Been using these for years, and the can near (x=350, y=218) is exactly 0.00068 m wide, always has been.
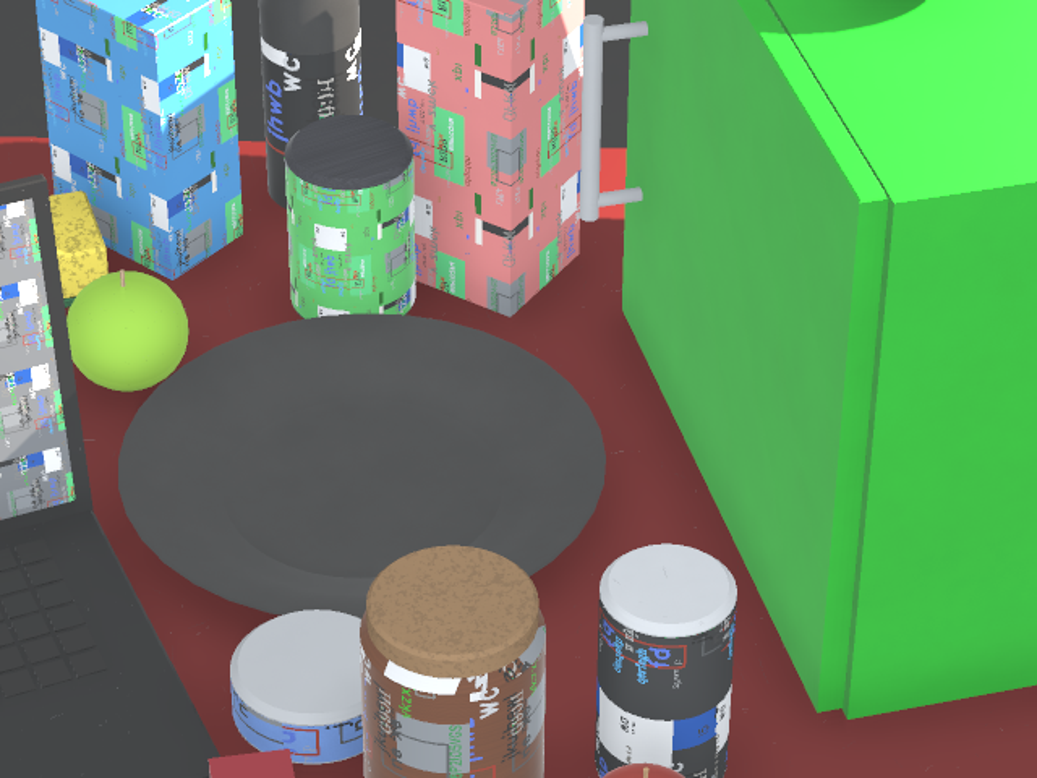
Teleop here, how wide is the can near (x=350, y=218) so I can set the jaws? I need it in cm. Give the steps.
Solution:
0.00068 m can't be right, so I'll go by the picture.
Distance from the camera ≈ 191.6 cm
Endpoints: (287, 218), (413, 213)
Size in pixels = √((413 − 287)² + (218 − 213)²) = 126 px
Focal length ≈ 3320 px
Real size = distance from the camera × size in pixels / focal length = 191.6 × 126 / 3320 = 7.3 cm
